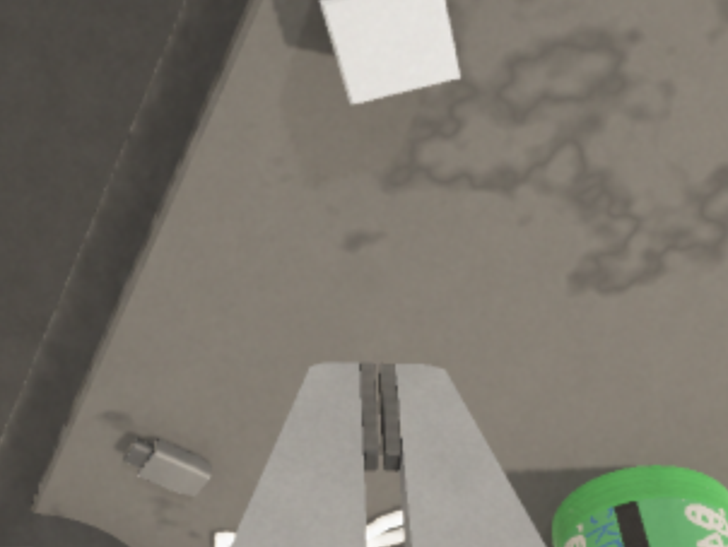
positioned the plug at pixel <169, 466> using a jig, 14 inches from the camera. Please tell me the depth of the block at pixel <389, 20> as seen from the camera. 8.9 inches
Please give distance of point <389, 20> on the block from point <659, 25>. 3.1 inches
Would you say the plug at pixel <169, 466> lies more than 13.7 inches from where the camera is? yes
